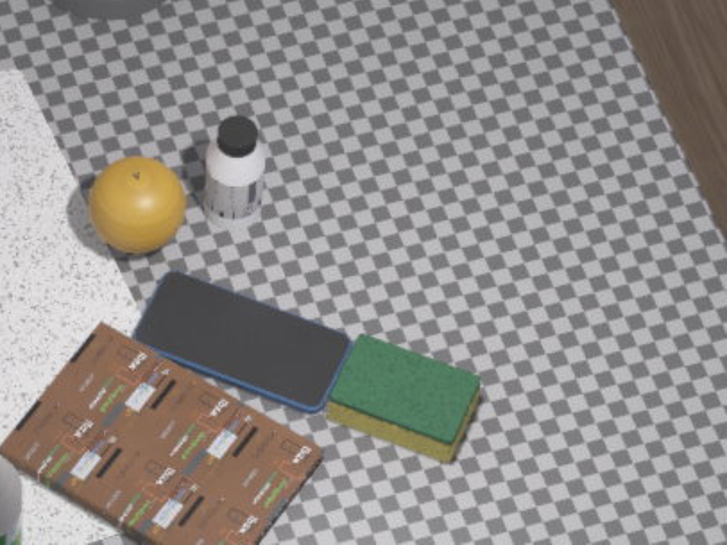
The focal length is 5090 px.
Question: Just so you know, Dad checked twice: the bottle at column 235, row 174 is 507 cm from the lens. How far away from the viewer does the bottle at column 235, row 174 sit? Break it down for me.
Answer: Distance = 507.0 cm (from the question)
There's nothing to calculate: the depth is 507.0 cm.
